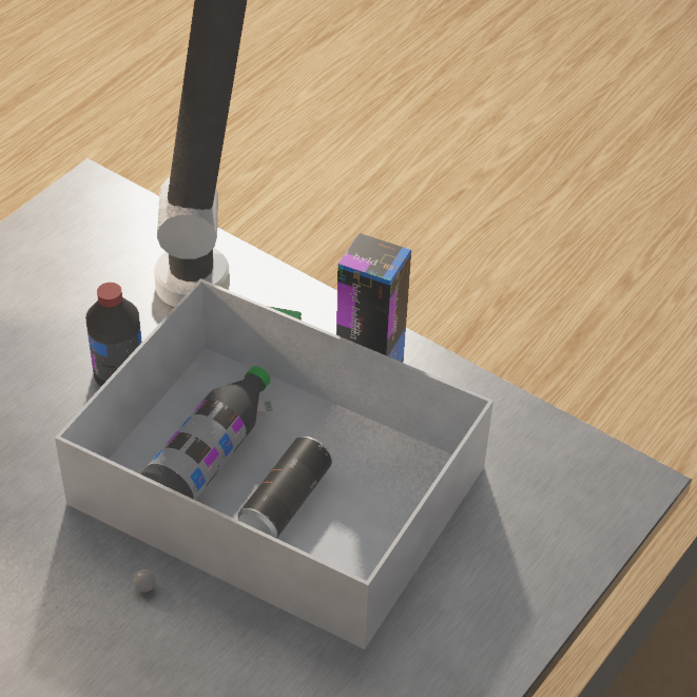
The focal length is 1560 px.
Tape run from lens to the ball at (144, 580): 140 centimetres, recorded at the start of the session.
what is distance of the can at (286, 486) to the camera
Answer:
145 centimetres
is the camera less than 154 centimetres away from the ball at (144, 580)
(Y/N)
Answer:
Y
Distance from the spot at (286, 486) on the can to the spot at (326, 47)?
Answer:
191 centimetres
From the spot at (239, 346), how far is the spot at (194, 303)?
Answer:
7 centimetres
